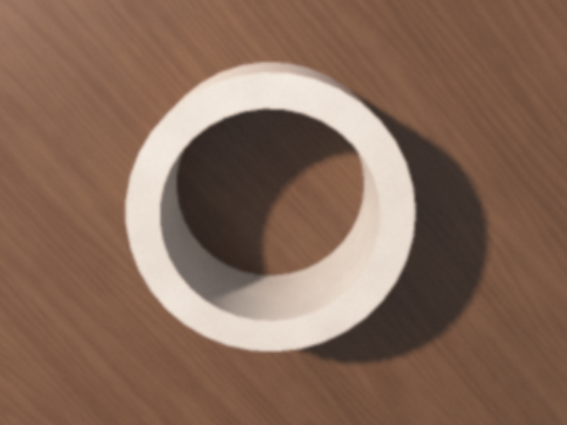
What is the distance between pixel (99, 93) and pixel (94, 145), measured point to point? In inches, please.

0.8 inches.

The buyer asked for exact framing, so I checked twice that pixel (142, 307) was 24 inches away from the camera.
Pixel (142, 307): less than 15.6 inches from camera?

No.

